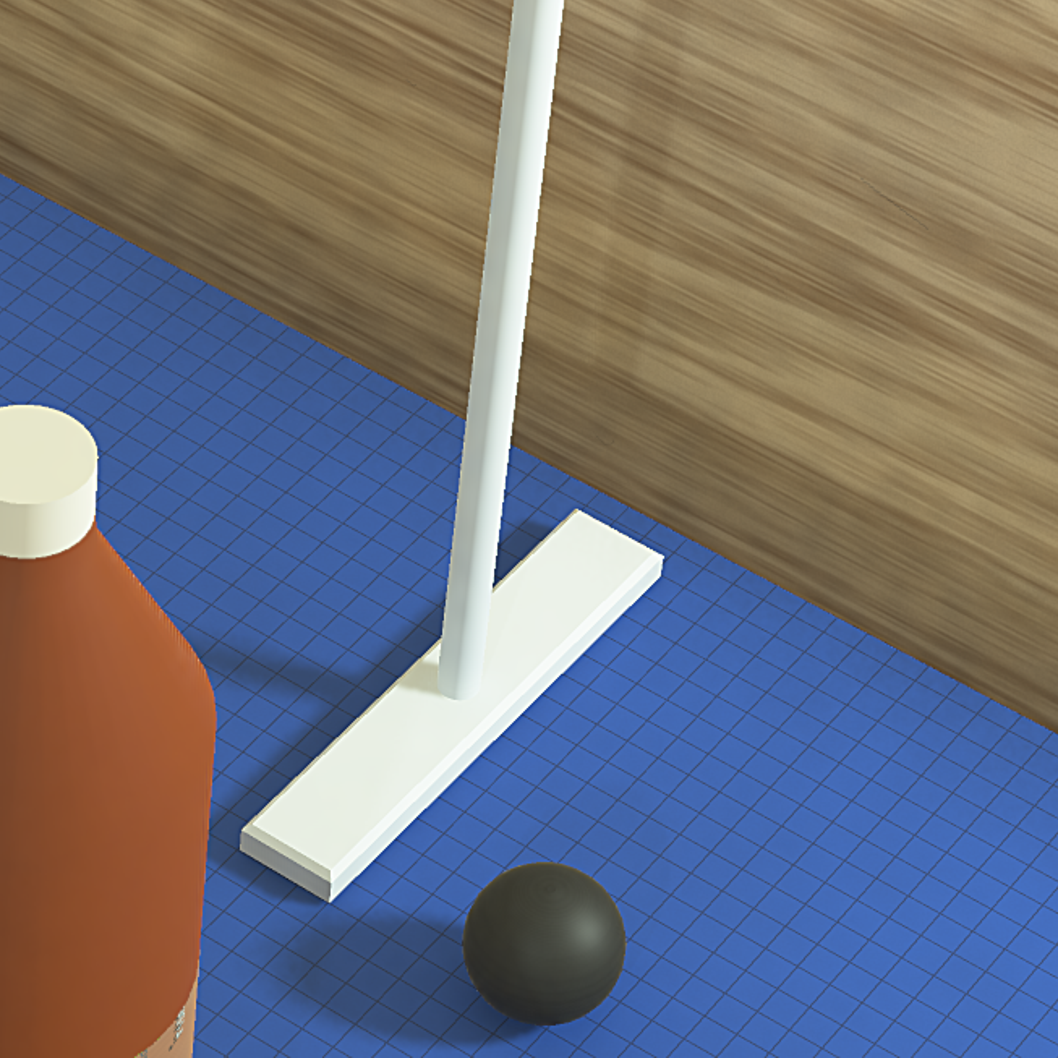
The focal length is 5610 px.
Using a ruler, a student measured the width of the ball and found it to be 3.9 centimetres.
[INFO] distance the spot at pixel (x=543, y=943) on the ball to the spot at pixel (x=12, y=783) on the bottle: 26.8 centimetres
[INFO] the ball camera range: 133.3 centimetres
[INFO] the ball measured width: 3.9 centimetres
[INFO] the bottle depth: 110.1 centimetres
